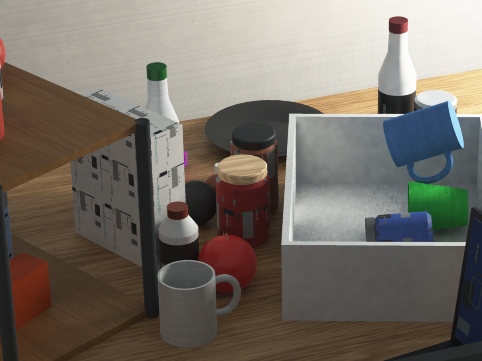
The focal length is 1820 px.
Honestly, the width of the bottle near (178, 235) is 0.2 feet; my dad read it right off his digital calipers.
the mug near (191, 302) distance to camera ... 8.7 feet
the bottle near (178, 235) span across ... 0.2 feet
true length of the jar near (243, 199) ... 0.4 feet
